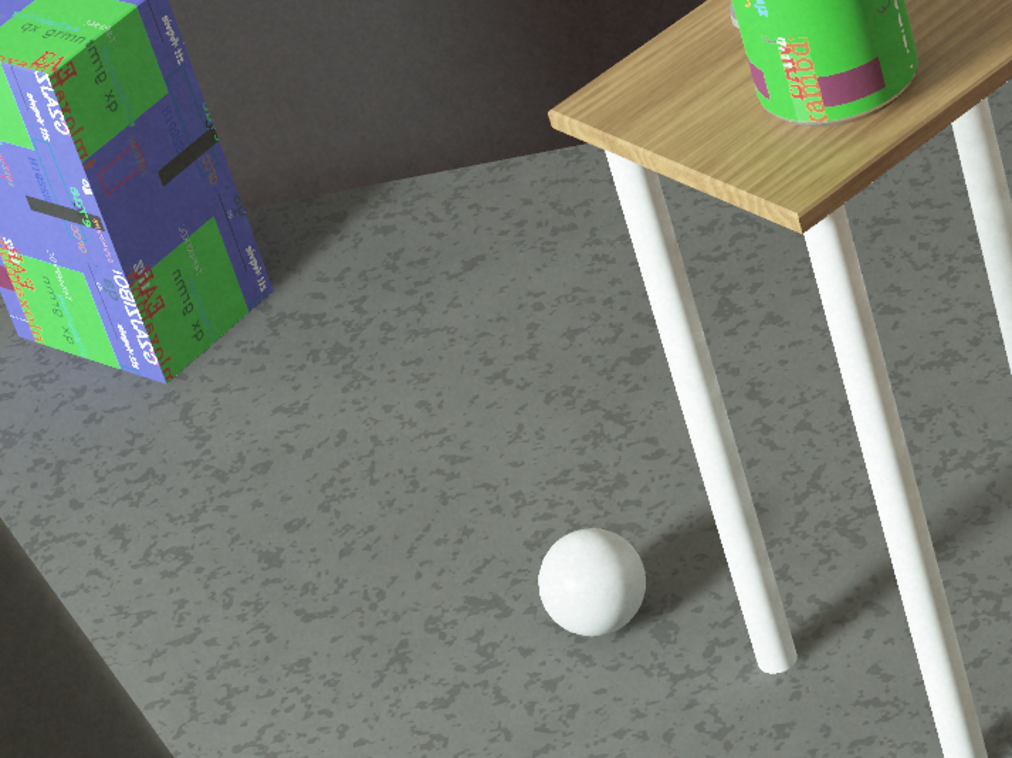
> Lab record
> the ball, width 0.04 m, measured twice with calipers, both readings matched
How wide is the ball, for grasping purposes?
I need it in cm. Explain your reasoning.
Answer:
Physical span ≈ 4.0 cm (as stated)
No estimate is needed, so the answer is 4.0 cm.
